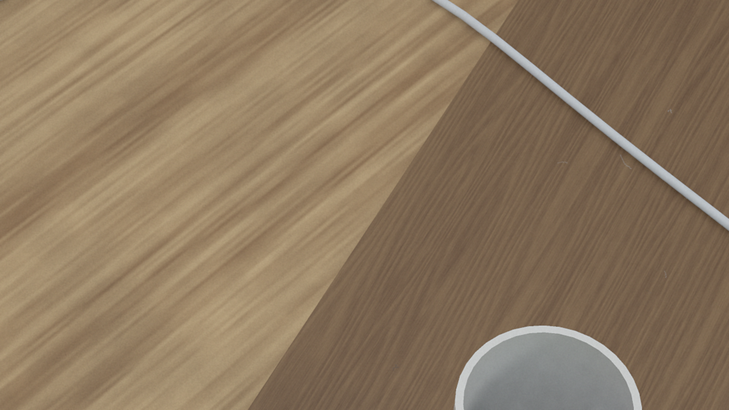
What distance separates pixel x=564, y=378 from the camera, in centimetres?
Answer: 67 centimetres
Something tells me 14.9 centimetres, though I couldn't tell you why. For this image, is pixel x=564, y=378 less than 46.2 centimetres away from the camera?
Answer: nope
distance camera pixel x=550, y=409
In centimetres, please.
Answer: 69.3 centimetres
